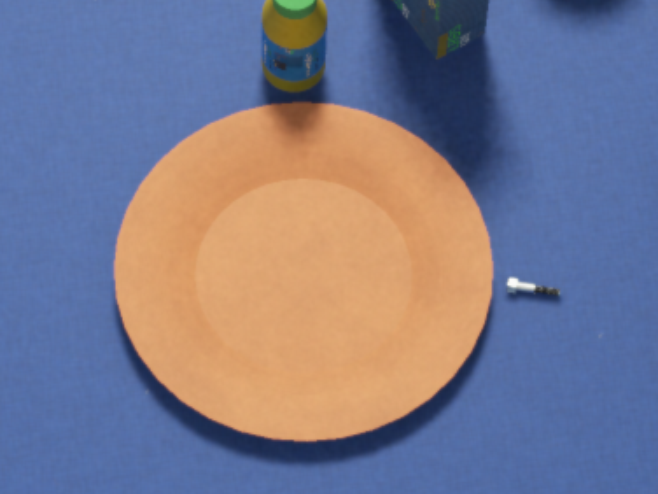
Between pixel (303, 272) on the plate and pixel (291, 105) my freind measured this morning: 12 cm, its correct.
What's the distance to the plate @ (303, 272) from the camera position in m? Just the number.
2.23

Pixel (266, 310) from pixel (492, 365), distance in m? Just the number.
0.15

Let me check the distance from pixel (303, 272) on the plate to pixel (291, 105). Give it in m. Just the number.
0.12

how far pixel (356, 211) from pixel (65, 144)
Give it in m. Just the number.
0.2

